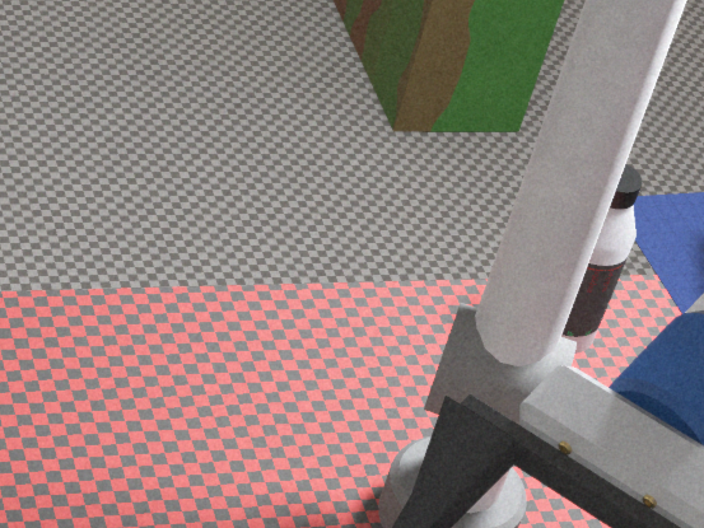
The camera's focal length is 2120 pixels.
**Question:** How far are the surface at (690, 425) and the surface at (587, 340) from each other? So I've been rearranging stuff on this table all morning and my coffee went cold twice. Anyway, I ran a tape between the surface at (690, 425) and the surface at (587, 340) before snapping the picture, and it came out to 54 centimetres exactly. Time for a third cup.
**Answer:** 54 centimetres

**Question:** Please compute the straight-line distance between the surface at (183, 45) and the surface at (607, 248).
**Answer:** Approx. 140.2 centimetres

